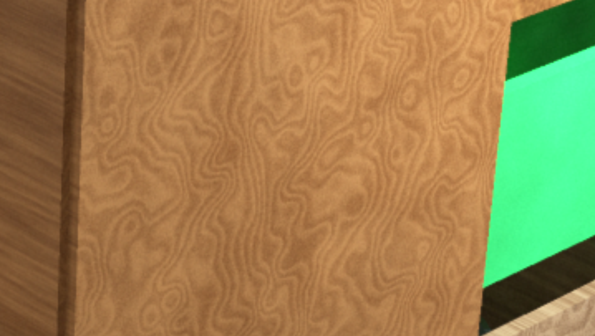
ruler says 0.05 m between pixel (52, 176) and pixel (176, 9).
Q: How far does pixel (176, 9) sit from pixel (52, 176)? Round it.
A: 0.05 m
